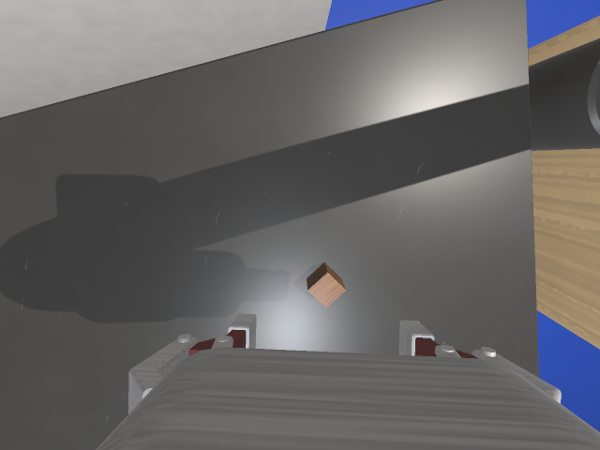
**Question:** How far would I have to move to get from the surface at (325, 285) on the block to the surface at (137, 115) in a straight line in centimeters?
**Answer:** Around 20.7 cm

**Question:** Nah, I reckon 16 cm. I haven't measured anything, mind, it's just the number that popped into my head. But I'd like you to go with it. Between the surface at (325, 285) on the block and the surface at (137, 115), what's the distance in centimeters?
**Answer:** Around 20.7 cm

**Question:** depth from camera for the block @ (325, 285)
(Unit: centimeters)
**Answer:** Around 22.9 cm

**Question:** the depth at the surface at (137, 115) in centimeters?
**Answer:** Around 21.6 cm

